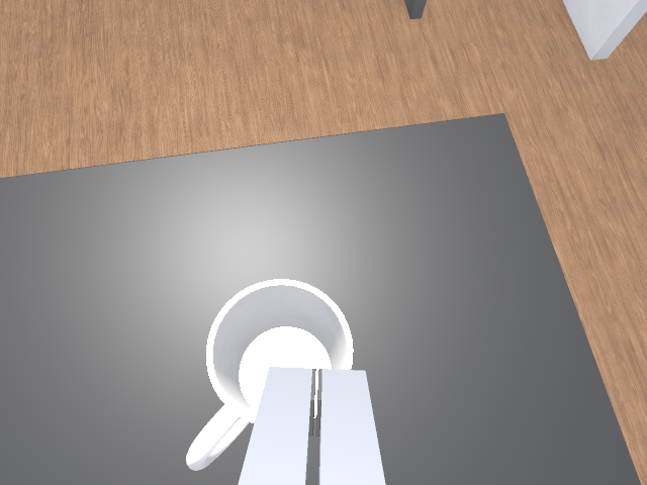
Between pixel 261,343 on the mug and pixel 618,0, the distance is 1545 millimetres.
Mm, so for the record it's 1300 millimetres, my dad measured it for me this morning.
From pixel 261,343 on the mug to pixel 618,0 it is 1300 millimetres.
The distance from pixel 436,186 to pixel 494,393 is 135 millimetres.
